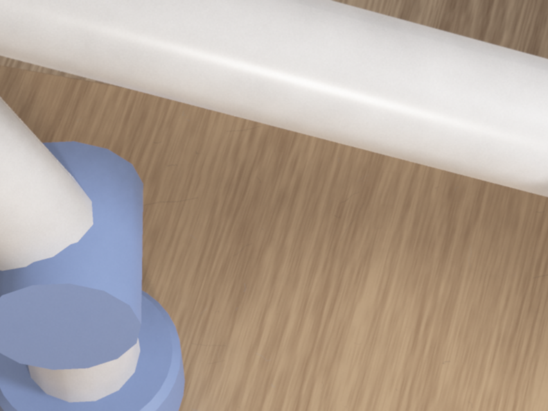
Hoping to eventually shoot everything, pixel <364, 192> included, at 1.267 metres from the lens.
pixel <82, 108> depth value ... 1.459 metres.
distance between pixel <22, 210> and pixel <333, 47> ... 0.191 metres.
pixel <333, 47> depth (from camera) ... 1.068 metres.
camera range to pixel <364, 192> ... 1.416 metres.
